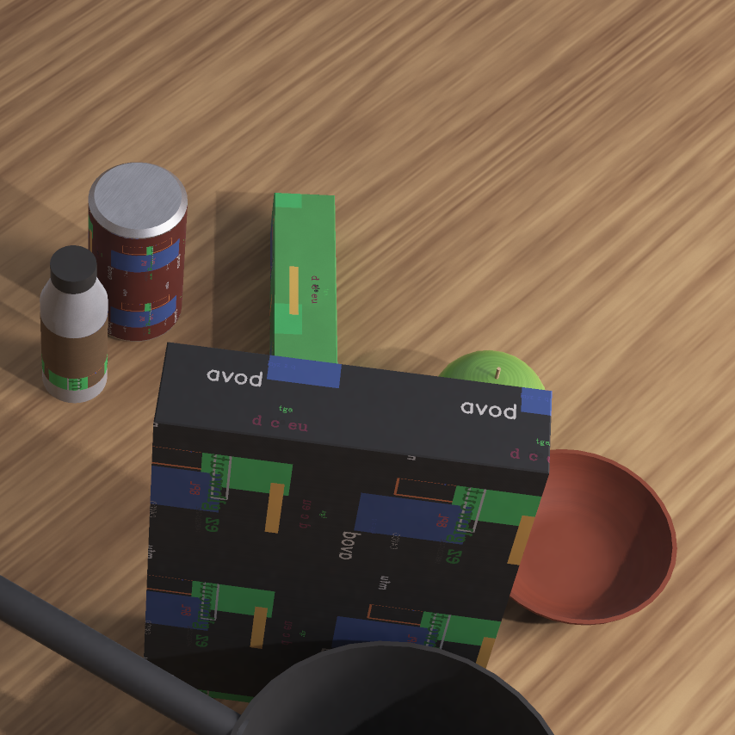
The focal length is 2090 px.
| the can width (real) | 0.06 m |
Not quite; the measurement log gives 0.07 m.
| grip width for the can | 0.07 m |
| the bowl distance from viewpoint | 1.55 m |
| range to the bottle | 1.53 m |
